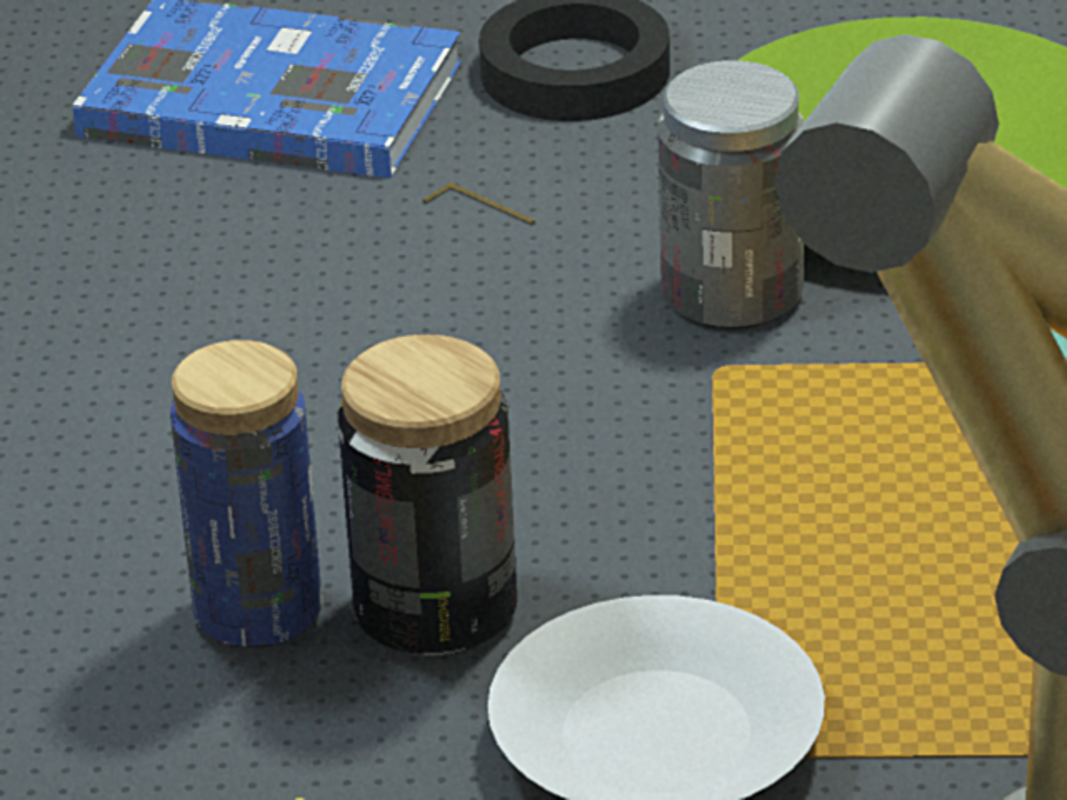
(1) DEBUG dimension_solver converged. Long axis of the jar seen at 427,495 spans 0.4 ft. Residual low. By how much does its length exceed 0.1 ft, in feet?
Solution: 0.3 ft
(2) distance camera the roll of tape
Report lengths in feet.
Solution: approximately 5.6 ft
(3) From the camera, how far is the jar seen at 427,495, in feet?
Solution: approximately 4.4 ft
